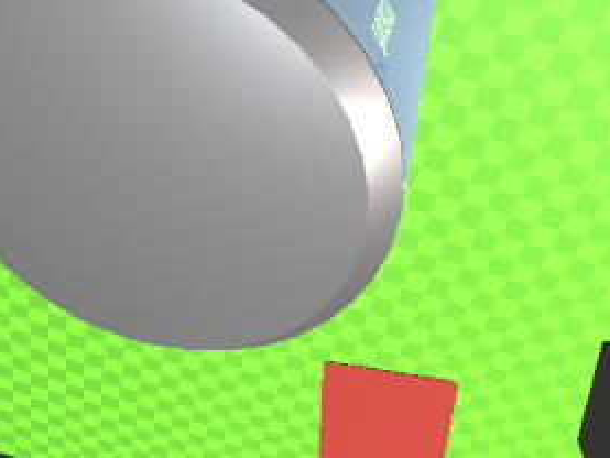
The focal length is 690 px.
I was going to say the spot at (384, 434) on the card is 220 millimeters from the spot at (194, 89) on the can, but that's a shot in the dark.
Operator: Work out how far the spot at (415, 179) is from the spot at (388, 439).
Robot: About 129 millimeters apart.
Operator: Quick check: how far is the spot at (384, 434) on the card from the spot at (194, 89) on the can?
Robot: Around 244 millimeters, point to point.
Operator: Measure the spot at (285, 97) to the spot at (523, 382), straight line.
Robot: I'd say 217 millimeters.
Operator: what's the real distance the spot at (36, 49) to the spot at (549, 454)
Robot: approx 267 millimeters
